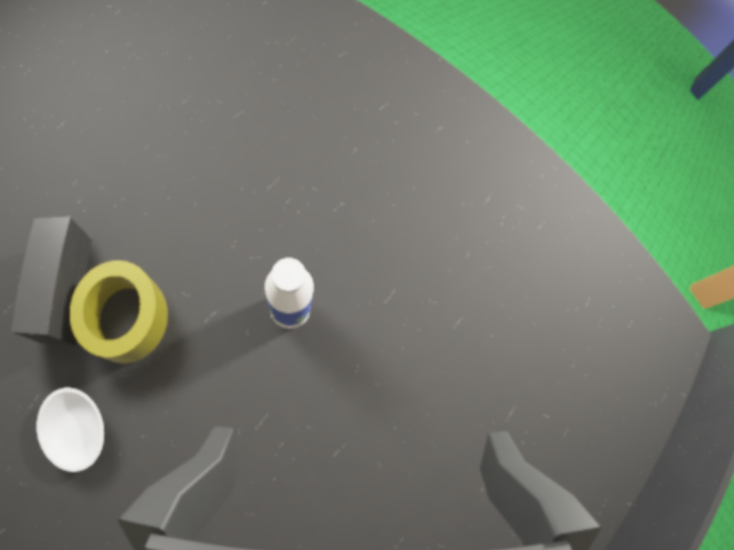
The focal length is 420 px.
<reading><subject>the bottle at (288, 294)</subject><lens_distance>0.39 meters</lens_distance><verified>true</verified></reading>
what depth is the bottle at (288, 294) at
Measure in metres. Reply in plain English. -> Seen from the camera, the bottle at (288, 294) lies at a depth of 0.39 meters.
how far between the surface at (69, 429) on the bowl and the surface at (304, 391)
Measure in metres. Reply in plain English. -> Between the surface at (69, 429) on the bowl and the surface at (304, 391), the distance is 0.3 meters.
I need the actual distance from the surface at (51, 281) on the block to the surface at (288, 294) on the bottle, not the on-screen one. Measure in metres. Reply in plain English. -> The surface at (51, 281) on the block and the surface at (288, 294) on the bottle are 0.29 meters apart.
